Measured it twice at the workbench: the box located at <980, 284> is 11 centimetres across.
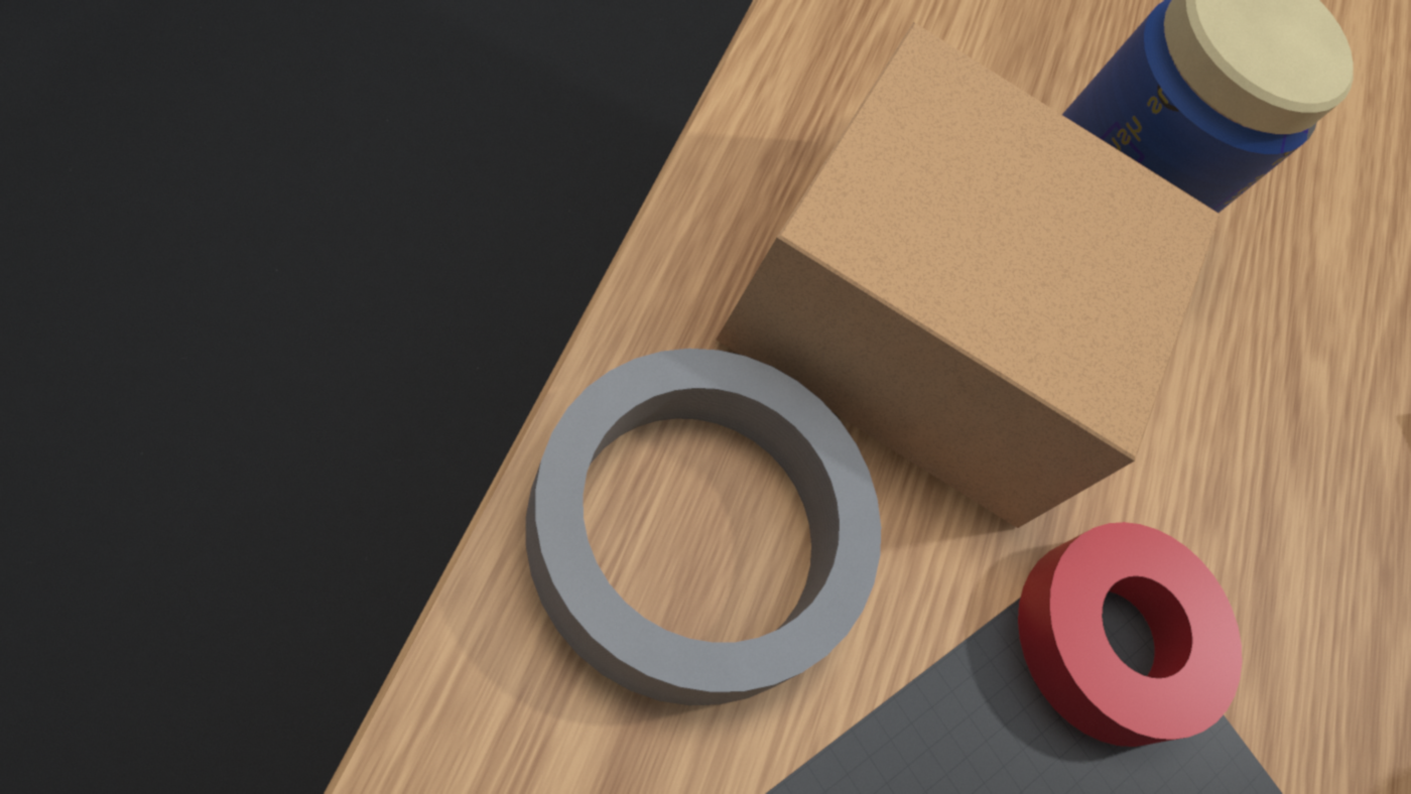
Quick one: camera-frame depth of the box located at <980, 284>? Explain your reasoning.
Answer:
Physical span ≈ 11.0 cm (from the question)
Edge pixels: (813, 180), (1157, 394)
Span in the image = √((1157 - 813)² + (394 - 180)²) = 405 px
Focal length ≈ 1070 px
Distance = focal length × physical span / span in the image = 1070 × 11.0 / 405 = 29.1 cm
